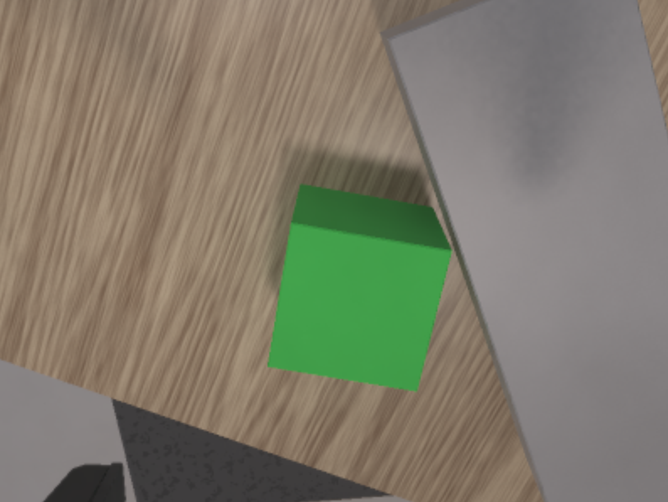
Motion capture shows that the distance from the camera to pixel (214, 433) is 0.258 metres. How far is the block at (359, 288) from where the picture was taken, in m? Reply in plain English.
In camera coordinates, the block at (359, 288) has a depth of 0.19 metres.
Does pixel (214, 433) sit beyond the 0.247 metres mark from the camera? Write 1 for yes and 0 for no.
1
